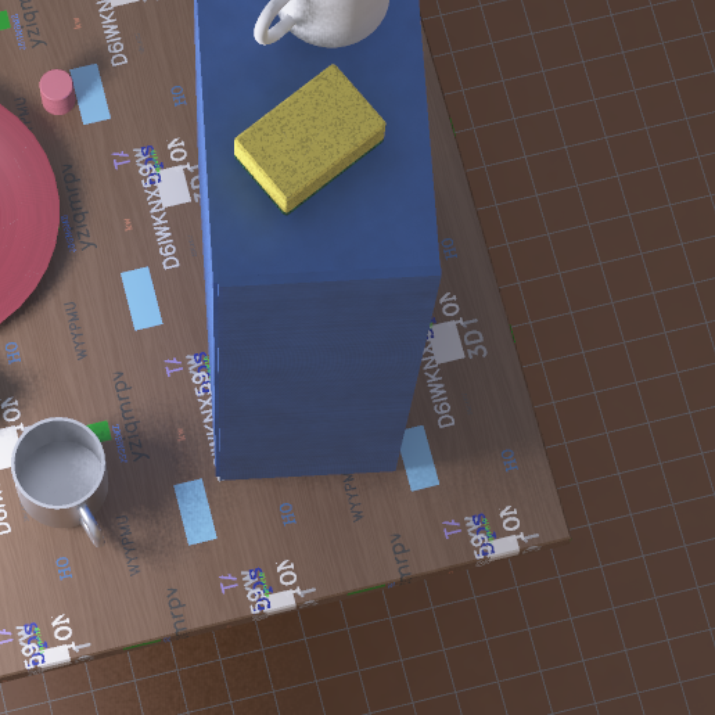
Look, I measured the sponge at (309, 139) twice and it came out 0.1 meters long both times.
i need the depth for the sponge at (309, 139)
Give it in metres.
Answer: 2.2
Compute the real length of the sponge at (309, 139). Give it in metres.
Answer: 0.1
